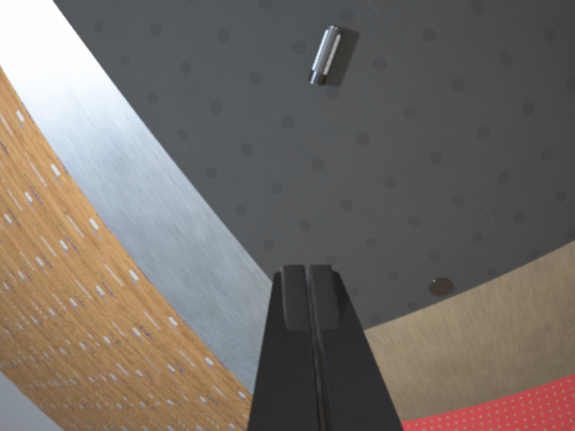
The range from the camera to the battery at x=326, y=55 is 29.5 cm.
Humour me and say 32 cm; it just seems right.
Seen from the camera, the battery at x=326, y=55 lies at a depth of 29.5 cm.
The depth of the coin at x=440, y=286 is 39.4 cm.
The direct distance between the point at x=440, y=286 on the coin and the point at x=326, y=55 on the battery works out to 26.2 cm.
